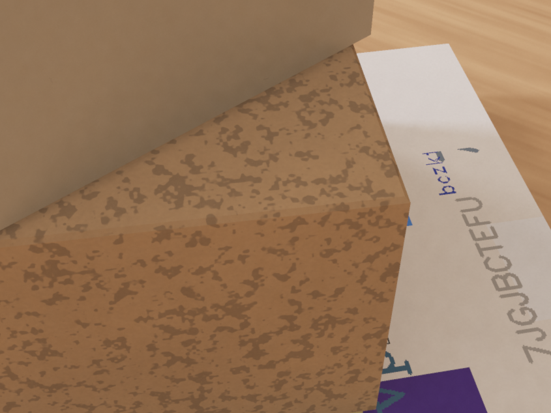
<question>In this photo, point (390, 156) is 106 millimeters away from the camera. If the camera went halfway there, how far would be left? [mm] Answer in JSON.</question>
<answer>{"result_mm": 53}</answer>
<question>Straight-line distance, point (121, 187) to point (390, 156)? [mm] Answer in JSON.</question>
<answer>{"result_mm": 33}</answer>
